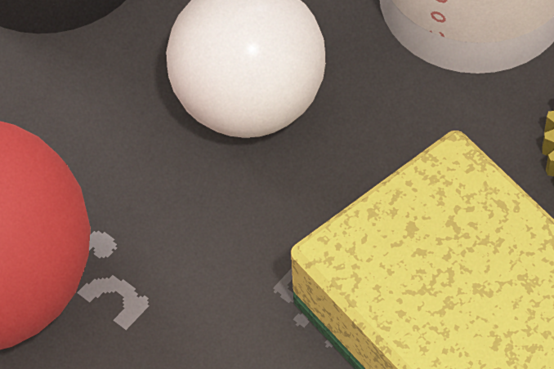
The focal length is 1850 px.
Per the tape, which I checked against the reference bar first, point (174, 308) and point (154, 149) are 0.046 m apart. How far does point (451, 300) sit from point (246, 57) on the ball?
0.077 m
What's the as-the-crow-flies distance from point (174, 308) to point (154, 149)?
0.046 m
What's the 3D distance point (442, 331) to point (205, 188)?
0.082 m
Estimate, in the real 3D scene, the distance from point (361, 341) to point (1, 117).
0.12 m
